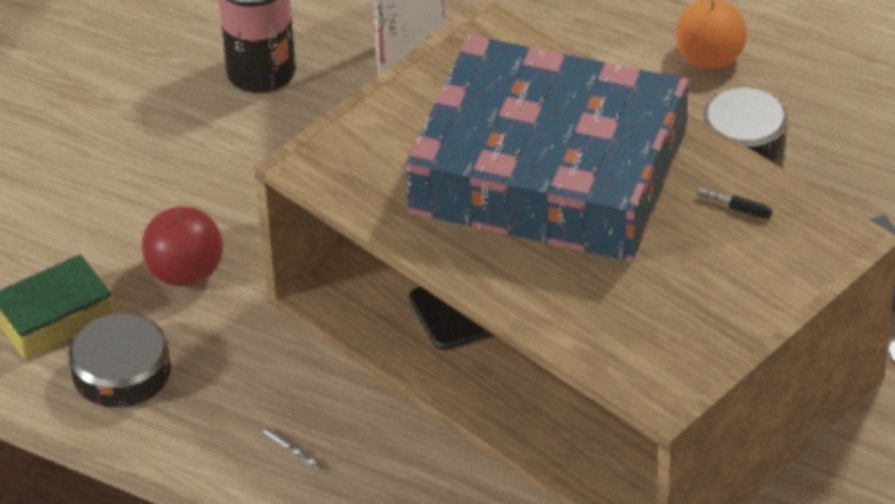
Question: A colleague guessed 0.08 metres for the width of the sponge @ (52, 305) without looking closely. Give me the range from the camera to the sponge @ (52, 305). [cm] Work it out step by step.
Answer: True size ~ 6.4 cm
Edge pixels: (37, 273), (68, 337)
Size in pixels = sqrt((68 - 37)**2 + (337 - 273)**2) = 71 px
Focal length ~ 3150 px
Distance = focal length * true size / size in pixels = 3150 * 6.4 / 71 = 283.9 cm
